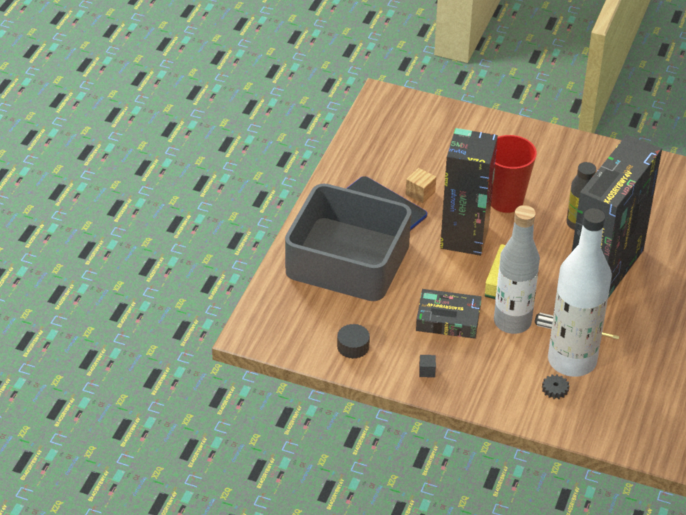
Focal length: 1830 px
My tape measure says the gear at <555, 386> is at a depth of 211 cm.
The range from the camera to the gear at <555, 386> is 211 cm.
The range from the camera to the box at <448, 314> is 217 cm.
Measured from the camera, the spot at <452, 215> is 224 cm away.
